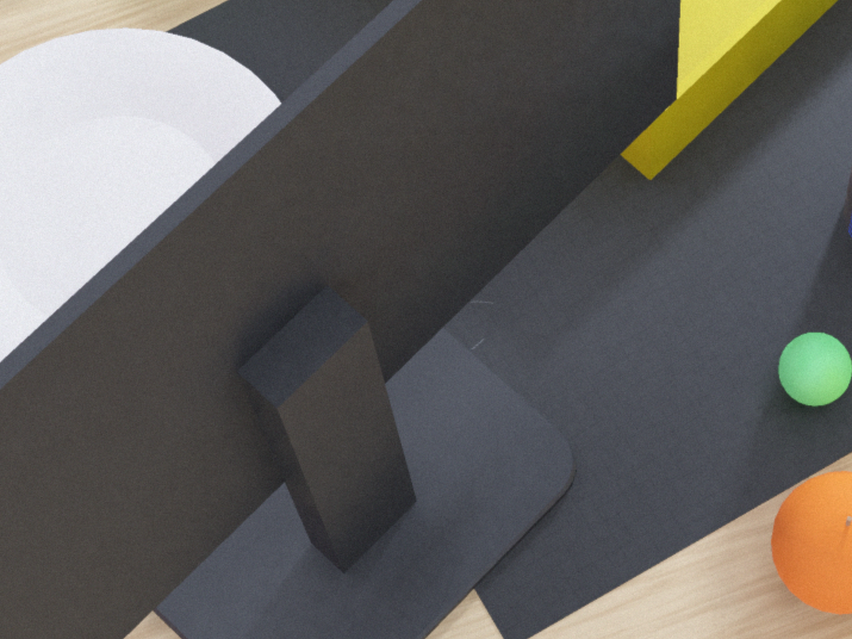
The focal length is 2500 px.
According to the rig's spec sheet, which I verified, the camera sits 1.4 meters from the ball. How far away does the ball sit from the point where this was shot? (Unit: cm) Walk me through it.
Distance = 140.0 cm (given)
There's nothing to calculate: the depth is 140.0 cm.
